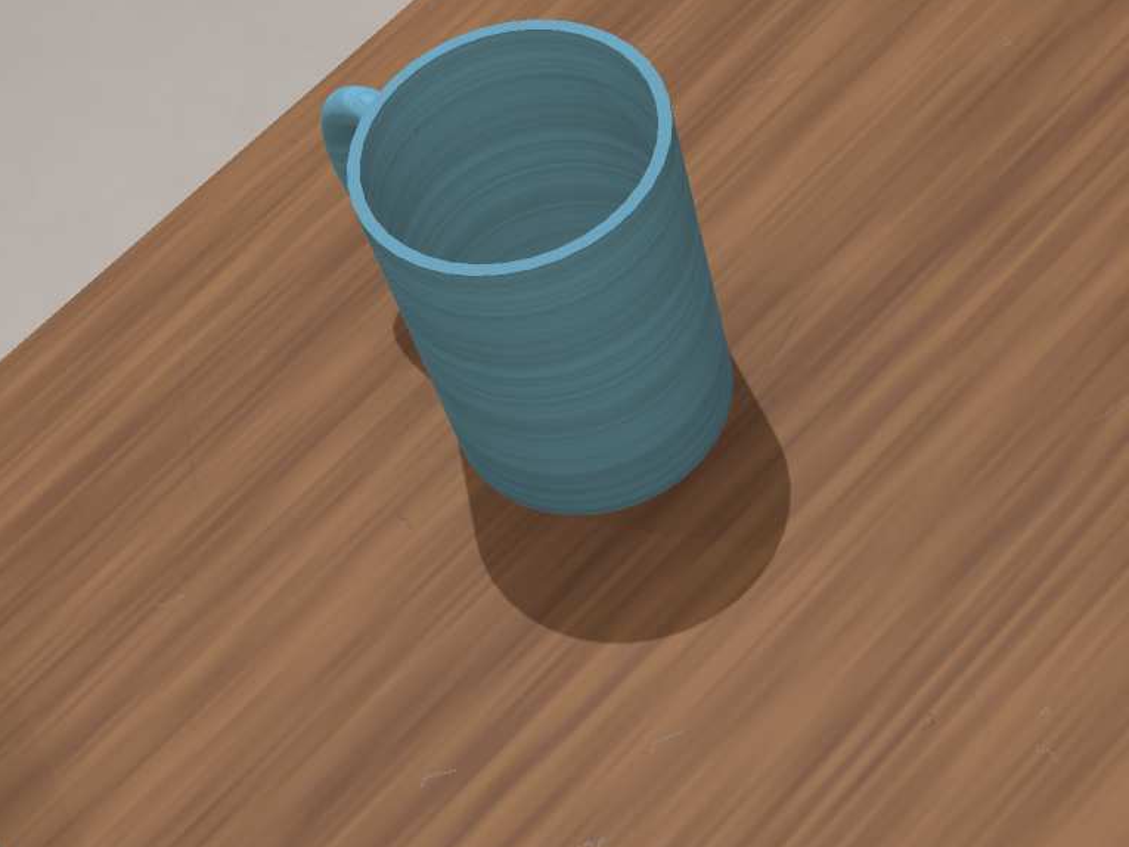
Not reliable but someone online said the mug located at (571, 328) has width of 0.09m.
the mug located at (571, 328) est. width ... 0.07m
